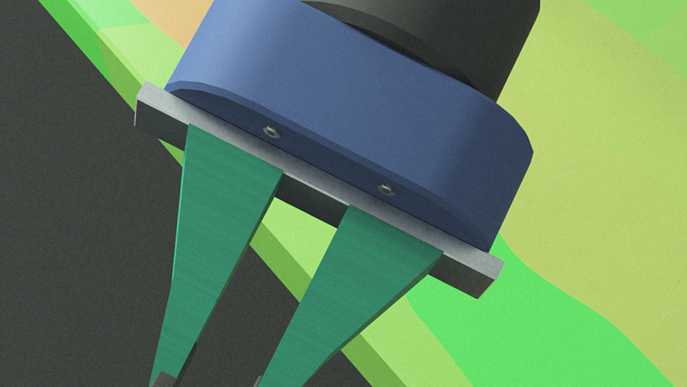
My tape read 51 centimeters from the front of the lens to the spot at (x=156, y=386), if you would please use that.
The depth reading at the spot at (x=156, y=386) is 51 centimeters.
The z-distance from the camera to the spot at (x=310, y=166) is 53 centimeters.
